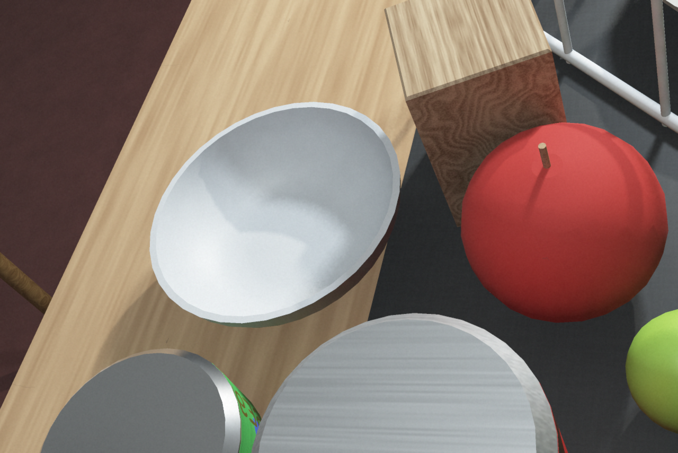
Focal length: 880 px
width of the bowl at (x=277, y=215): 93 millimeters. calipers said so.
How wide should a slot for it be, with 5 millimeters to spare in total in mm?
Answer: 98 millimeters
